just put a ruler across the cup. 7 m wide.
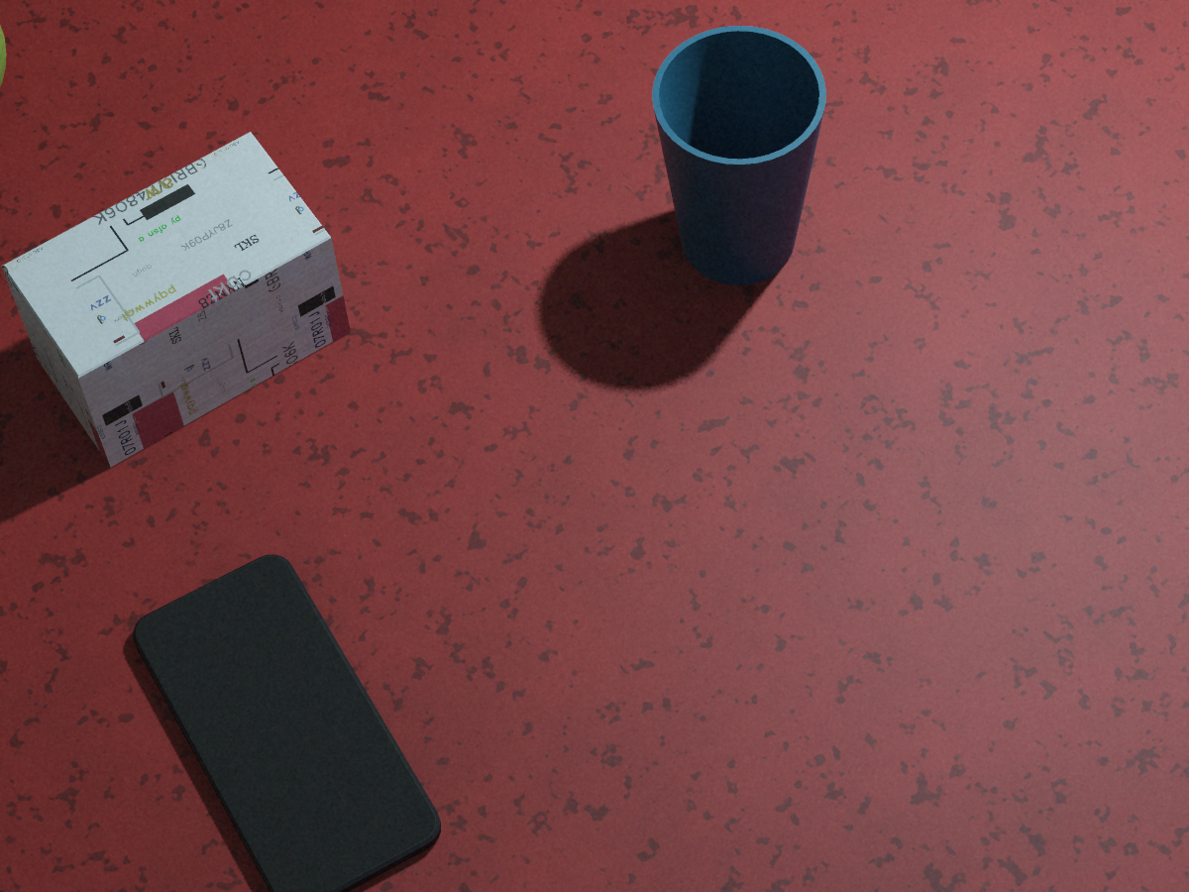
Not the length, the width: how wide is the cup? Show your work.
7 m can't be right, so I'll go by the picture.
Distance ≈ 126.1 cm
Edges: (660, 137), (809, 170)
Size in pixels = sqrt((809 - 660)^2 + (170 - 137)^2) = 153 px
Focal length ≈ 2880 px
Actual size = distance * size in pixels / focal length = 126.1 * 153 / 2880 = 6.7 cm
